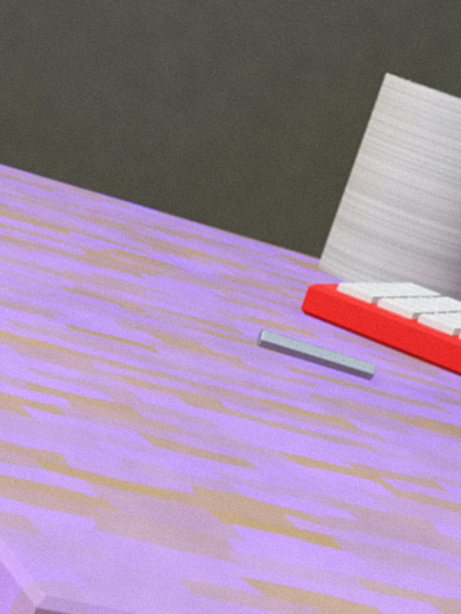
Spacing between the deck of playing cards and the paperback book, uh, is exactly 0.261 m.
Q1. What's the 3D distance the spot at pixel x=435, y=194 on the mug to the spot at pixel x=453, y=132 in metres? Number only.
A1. 0.032

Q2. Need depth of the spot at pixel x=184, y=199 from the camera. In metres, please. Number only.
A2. 4.468

